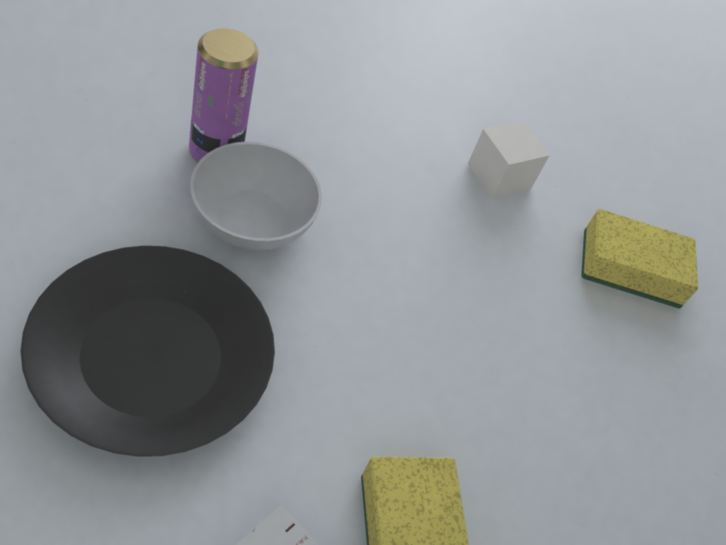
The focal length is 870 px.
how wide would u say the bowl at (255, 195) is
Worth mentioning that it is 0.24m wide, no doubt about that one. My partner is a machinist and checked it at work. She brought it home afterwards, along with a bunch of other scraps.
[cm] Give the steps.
True size ≈ 24.0 cm (from the question)
There's nothing to calculate: the width is 24.0 cm.
